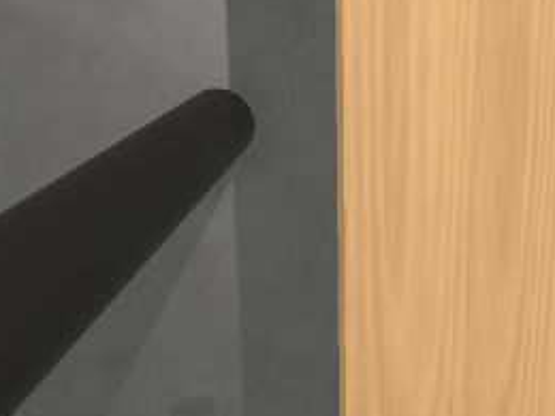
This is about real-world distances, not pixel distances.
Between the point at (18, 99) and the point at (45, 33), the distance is 9.1 cm.
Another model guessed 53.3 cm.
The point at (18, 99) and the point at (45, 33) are 9.1 cm apart.
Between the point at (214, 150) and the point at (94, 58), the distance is 28.3 cm.
